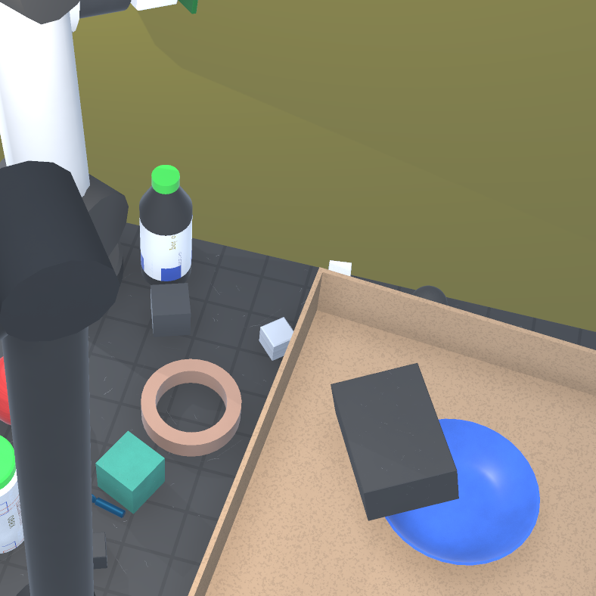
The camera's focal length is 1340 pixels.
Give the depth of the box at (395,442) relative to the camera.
It's about 4.3 feet away.
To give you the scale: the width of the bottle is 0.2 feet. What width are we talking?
Using the given value, 0.2 feet.
